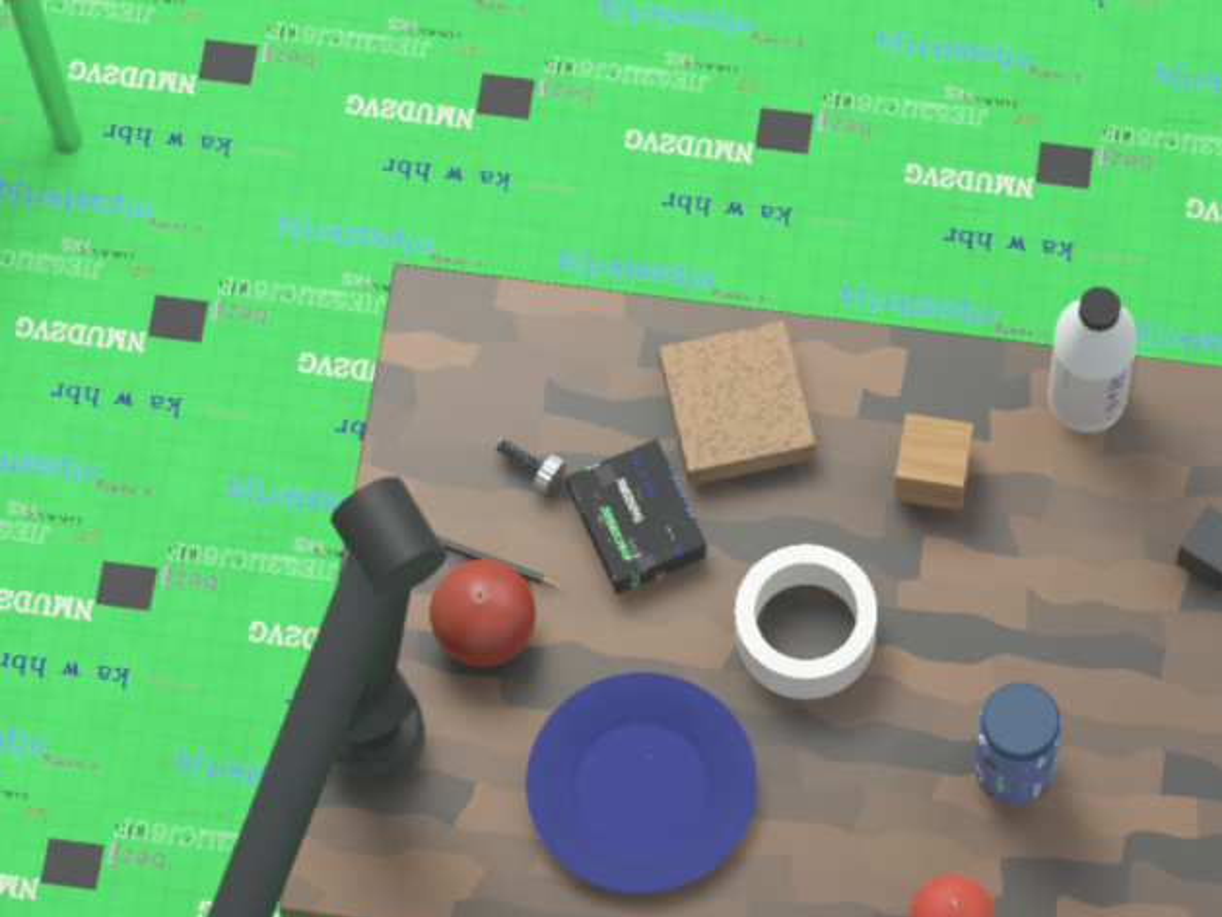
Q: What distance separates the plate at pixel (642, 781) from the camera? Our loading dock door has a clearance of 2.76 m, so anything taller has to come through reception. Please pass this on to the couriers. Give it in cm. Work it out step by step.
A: True size: about 16.6 cm
Opposite edges: (527, 782), (756, 782)
Apparent size = 756 - 527 = 229 px
Focal length: about 5140 px
Distance from the camera = focal length * true size / apparent size = 5140 * 16.6 / 229 = 372.6 cm
